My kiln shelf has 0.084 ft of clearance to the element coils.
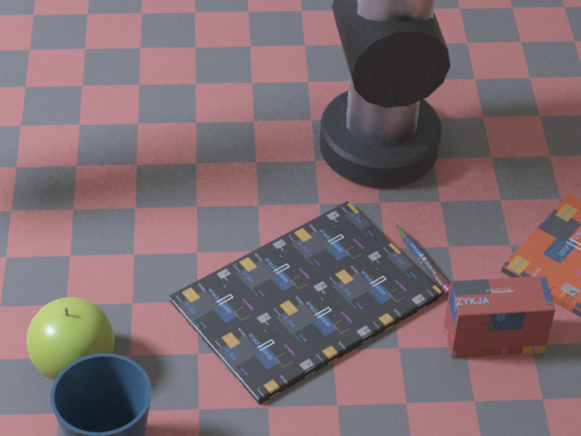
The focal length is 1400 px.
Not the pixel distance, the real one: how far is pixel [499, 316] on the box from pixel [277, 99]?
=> approx. 1.3 ft
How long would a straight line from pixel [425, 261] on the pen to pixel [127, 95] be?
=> approx. 1.2 ft
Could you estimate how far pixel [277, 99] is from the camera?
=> approx. 4.8 ft
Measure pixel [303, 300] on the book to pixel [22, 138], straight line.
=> approx. 1.2 ft
